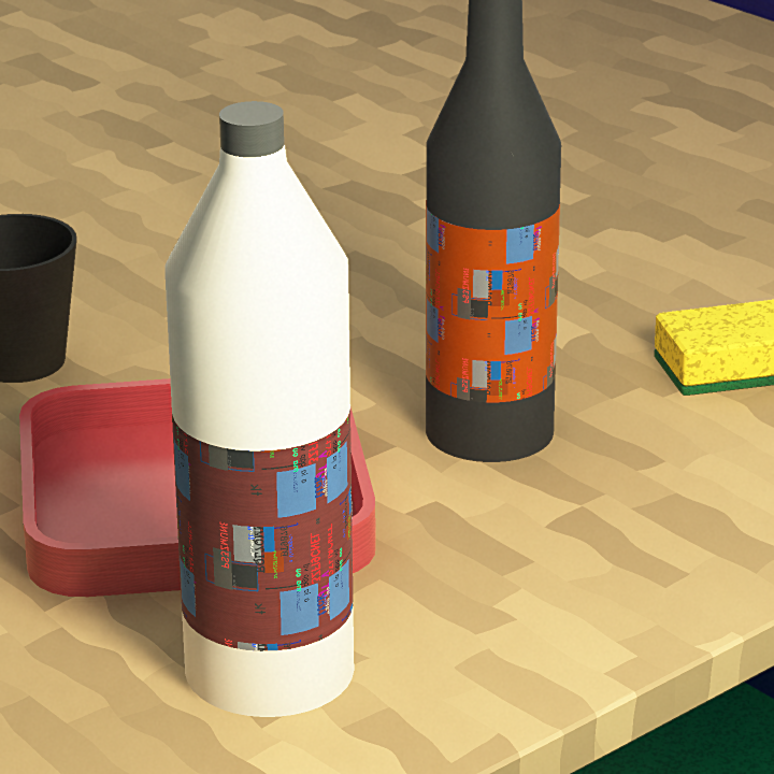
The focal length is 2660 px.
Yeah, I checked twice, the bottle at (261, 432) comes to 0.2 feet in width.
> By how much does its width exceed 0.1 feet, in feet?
0.1 feet
